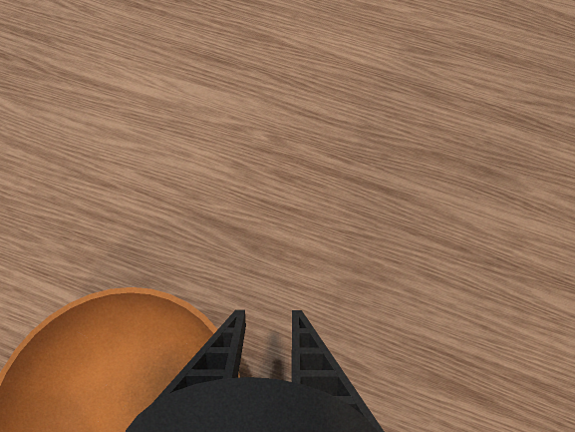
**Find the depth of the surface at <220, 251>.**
24.7 cm

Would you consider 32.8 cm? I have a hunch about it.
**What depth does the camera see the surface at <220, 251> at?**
24.7 cm

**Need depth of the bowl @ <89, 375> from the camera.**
22 cm

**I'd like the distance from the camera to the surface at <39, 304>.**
23.7 cm

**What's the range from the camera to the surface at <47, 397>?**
20.9 cm

